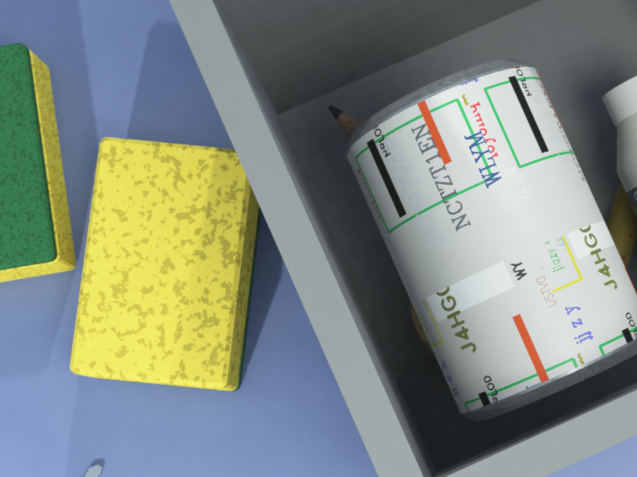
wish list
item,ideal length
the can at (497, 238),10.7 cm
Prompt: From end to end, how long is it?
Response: 10.9 cm.

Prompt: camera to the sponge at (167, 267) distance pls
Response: 50.1 cm.

